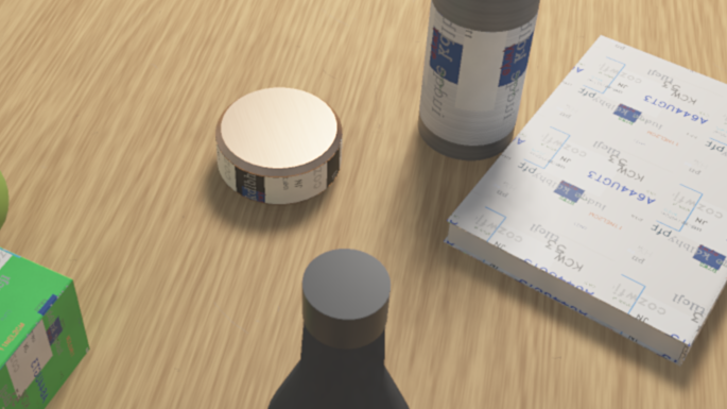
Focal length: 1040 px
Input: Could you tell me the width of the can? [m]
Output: Just about 0.081 m.
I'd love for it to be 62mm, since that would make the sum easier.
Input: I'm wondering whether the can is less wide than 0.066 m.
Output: no
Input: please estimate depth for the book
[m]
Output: I'd estimate 0.656 m.
